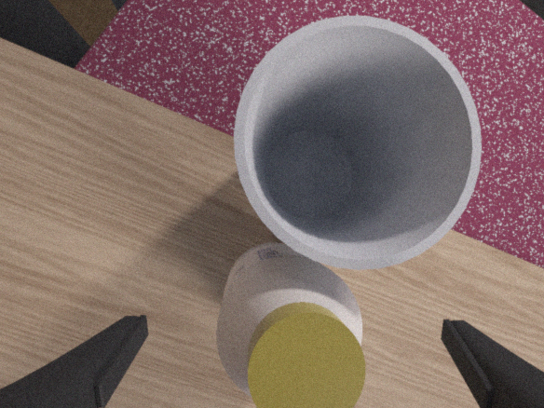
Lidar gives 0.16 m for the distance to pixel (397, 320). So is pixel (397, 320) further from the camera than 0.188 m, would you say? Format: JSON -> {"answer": false}
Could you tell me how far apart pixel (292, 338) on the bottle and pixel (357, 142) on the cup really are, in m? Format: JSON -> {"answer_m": 0.089}
